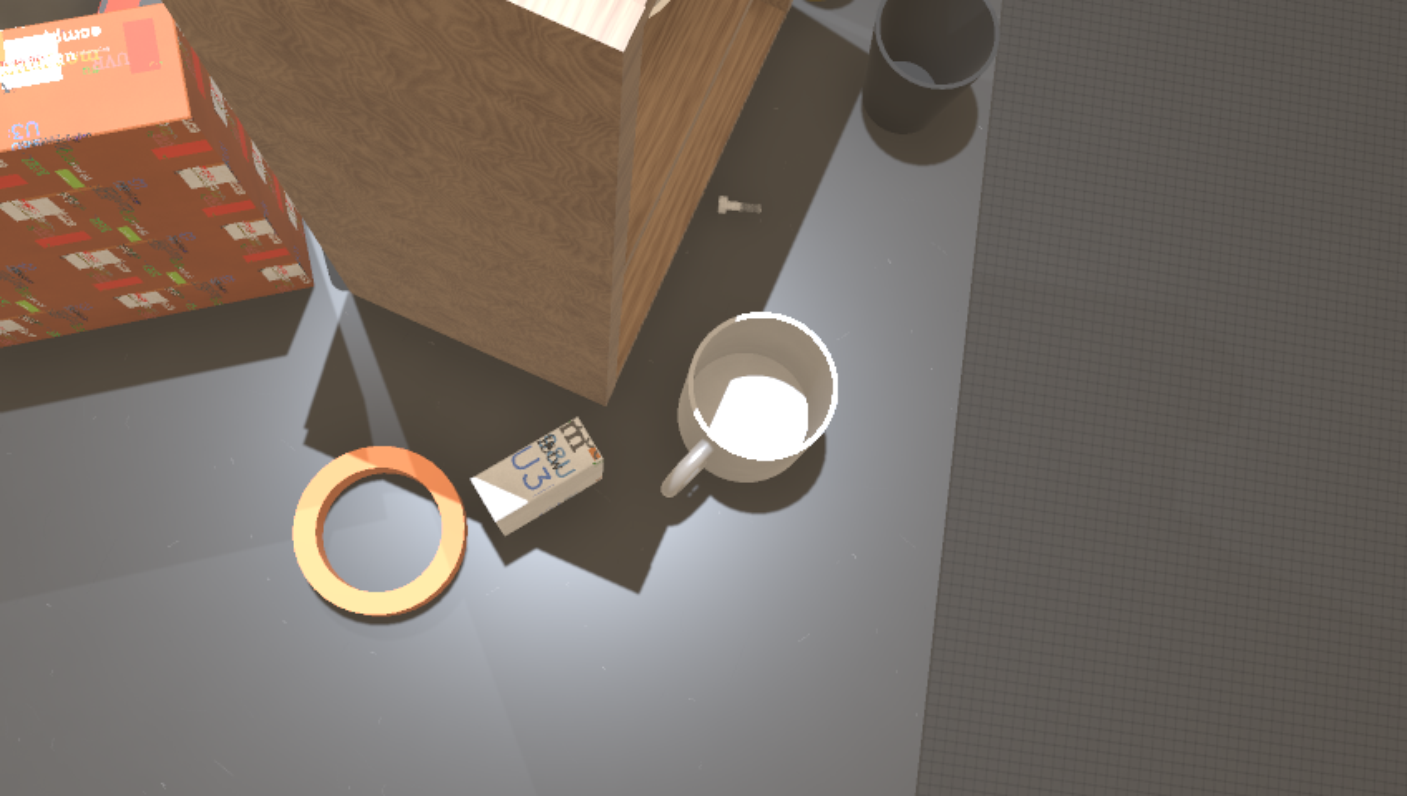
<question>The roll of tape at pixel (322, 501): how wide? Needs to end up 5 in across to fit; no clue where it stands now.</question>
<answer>It's about 4 in across.</answer>
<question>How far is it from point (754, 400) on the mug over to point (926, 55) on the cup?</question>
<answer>My estimate is 10.4 in.</answer>
